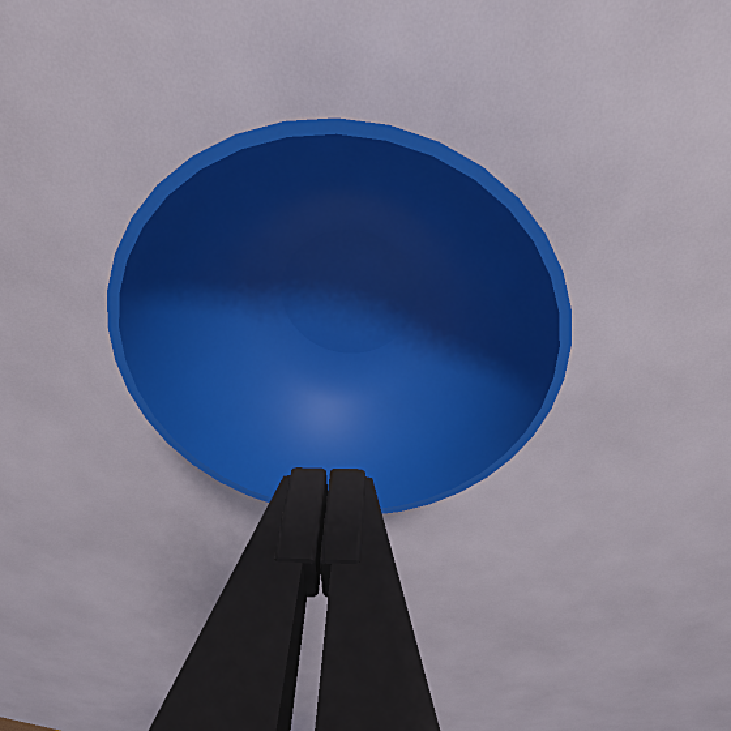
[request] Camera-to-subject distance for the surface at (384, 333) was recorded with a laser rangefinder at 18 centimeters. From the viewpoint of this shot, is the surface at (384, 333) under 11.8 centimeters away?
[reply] no
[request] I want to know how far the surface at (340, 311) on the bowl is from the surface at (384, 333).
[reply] about 1.9 centimeters
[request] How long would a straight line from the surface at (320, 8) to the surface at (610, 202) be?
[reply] about 10.4 centimeters
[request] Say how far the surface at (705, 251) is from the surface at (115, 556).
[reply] about 31.6 centimeters
